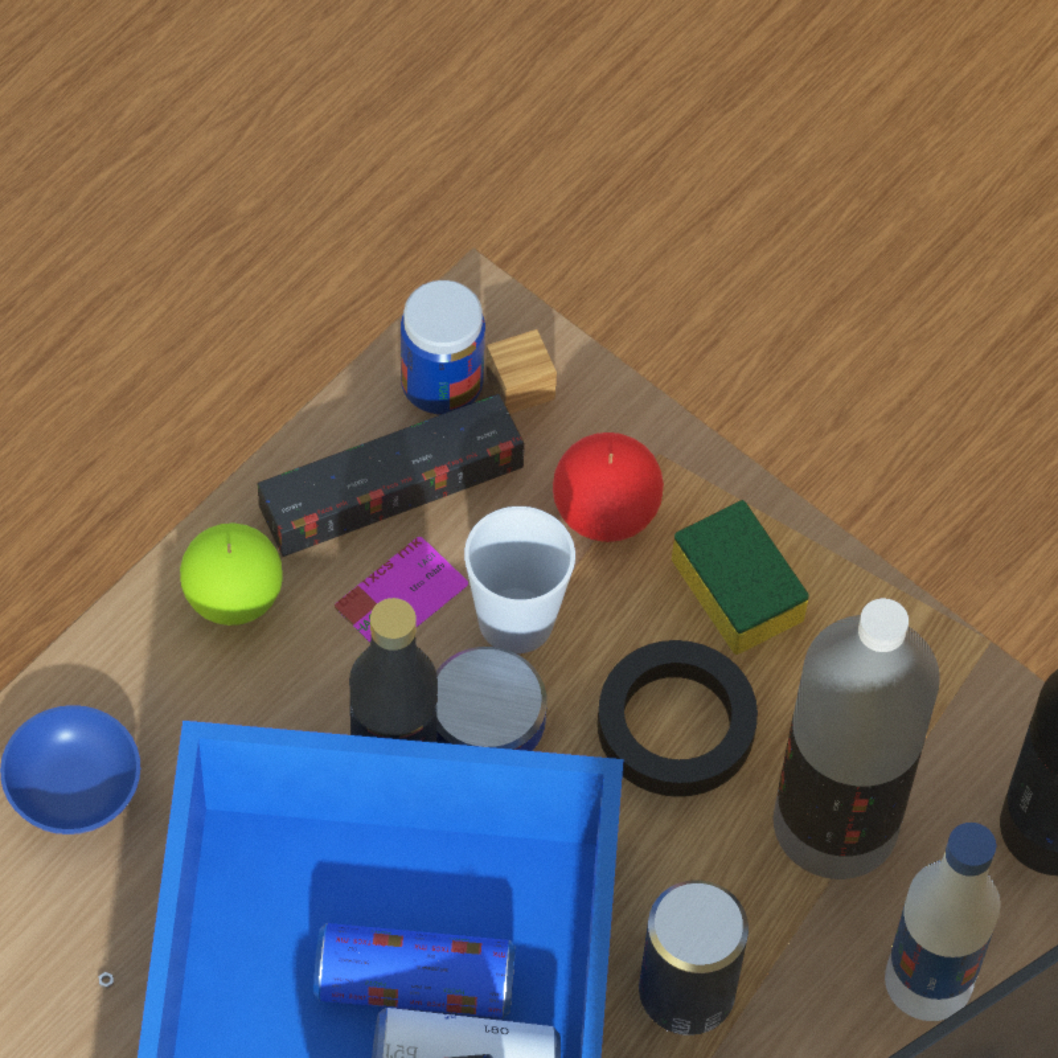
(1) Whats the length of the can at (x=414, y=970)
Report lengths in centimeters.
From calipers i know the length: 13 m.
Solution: I think there's been a mix-up: it looks like 13 cm, not 13 m.
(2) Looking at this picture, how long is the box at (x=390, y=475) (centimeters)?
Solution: about 20 cm
